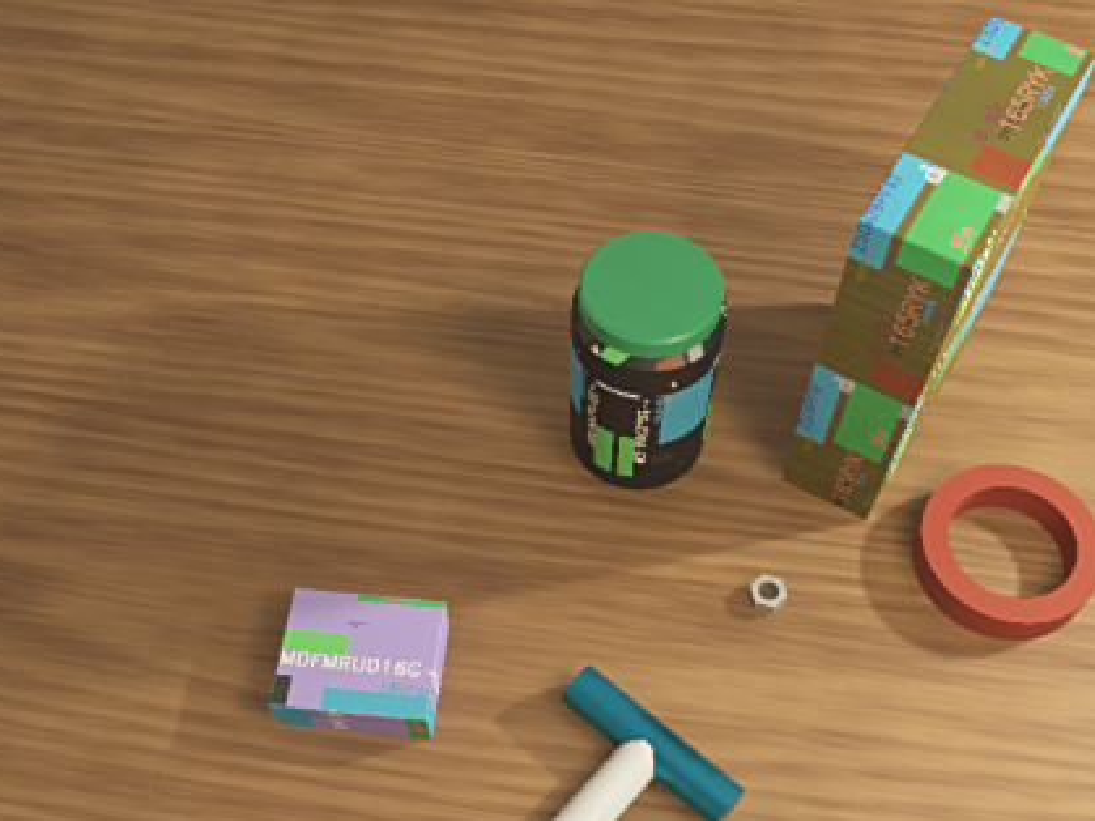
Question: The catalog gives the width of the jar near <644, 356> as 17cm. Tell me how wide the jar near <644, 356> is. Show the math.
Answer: Actual size ~ 17.0 cm (as stated)
Answer: 17.0 cm
